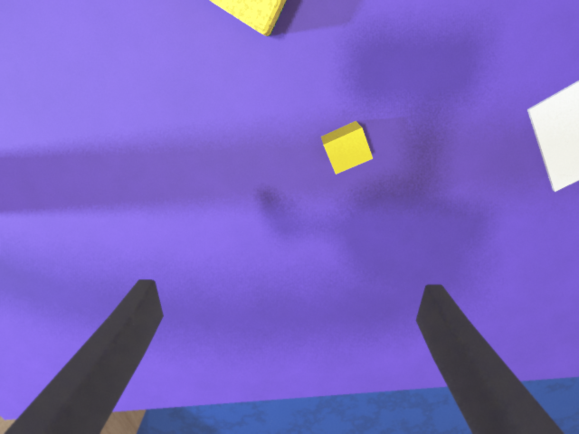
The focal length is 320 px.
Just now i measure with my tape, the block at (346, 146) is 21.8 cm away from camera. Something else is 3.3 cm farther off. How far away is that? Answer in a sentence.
That would be 25.1 cm.
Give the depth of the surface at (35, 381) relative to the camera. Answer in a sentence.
That's 37.5 cm.
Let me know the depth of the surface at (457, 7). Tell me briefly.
20.1 cm.
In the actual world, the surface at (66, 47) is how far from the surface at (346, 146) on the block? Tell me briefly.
20 cm
